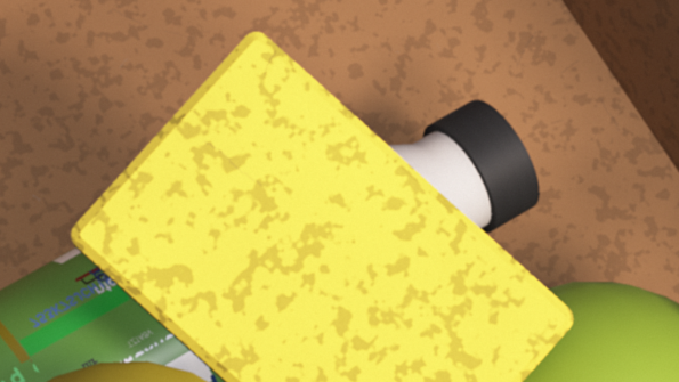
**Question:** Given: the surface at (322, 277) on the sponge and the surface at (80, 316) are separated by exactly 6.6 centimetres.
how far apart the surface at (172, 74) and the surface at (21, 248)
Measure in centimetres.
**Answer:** about 6.7 centimetres

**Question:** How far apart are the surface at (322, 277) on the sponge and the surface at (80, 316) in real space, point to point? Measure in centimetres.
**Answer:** 6.6 centimetres

